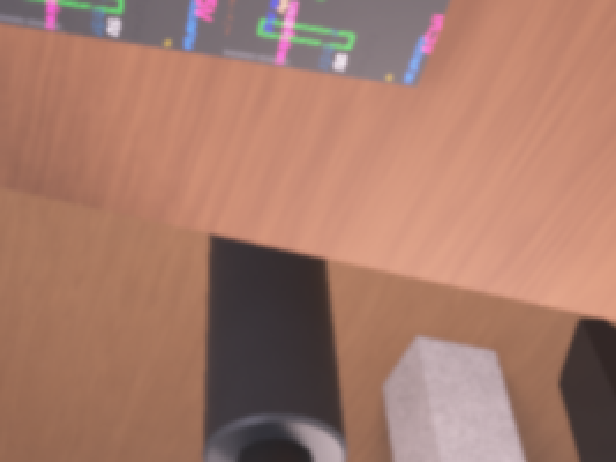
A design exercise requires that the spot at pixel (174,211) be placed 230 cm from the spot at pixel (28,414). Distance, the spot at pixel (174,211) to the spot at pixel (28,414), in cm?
155.4 cm.

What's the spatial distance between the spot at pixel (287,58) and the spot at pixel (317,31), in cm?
1.7 cm.

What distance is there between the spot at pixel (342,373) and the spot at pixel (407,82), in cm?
147.6 cm.

